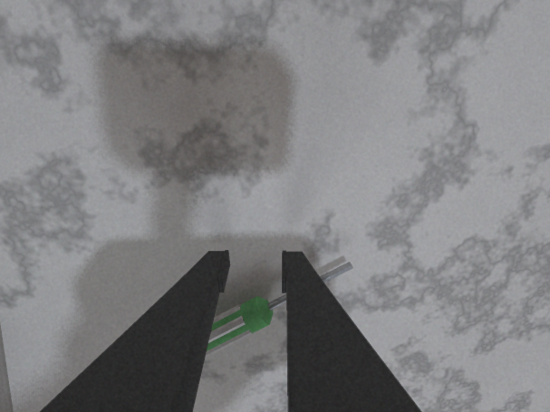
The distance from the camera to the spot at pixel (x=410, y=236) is 4.8 in.
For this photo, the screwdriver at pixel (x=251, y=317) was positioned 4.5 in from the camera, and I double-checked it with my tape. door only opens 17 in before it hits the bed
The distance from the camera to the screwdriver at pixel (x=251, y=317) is 4.5 in.
